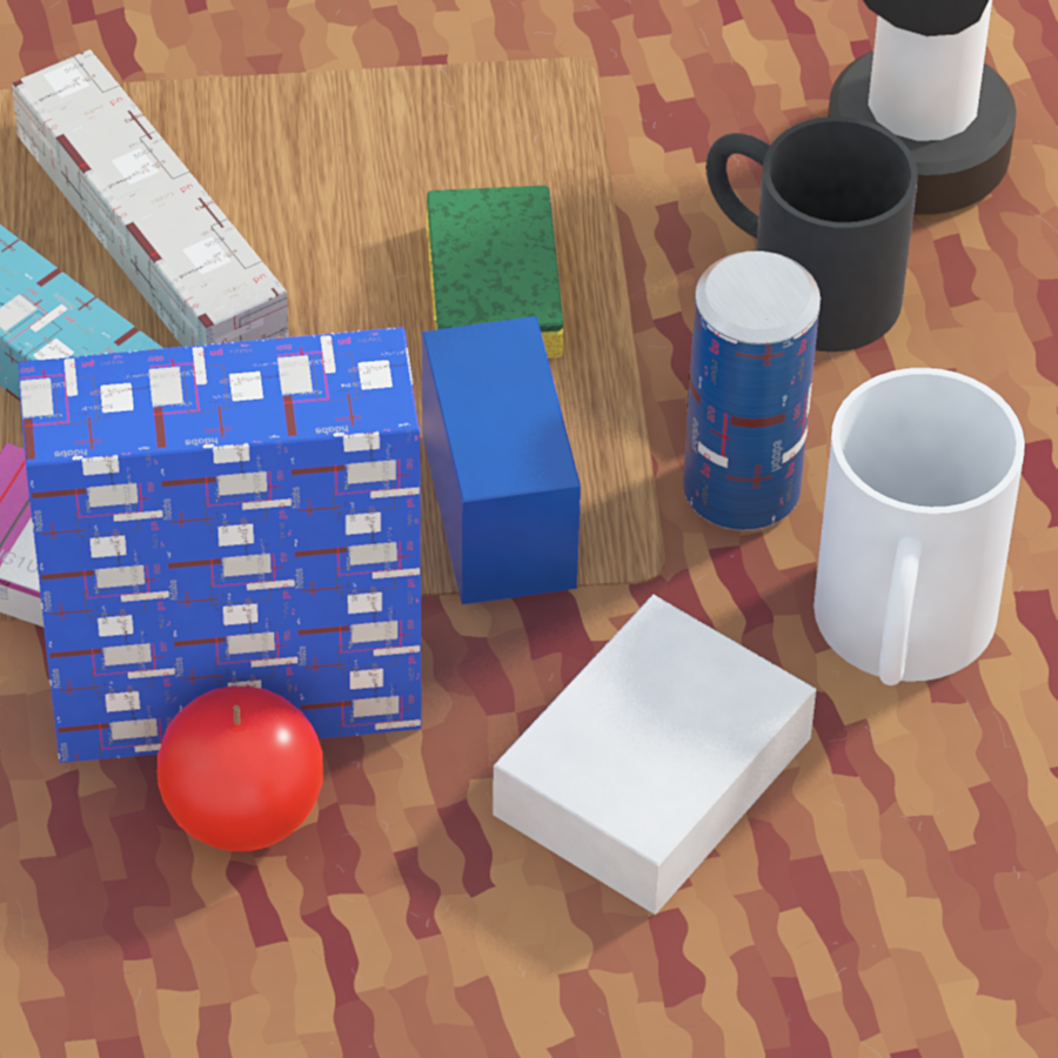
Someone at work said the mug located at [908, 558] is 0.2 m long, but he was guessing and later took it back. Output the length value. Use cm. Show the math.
Distance from the camera ≈ 185.2 cm
Edge pixels: (902, 680), (935, 369)
Span in pixels = √((935 − 902)² + (680 − 369)²) = 313 px
Focal length ≈ 4340 px
True span = distance from the camera × span in pixels / focal length = 185.2 × 313 / 4340 = 13.4 cm
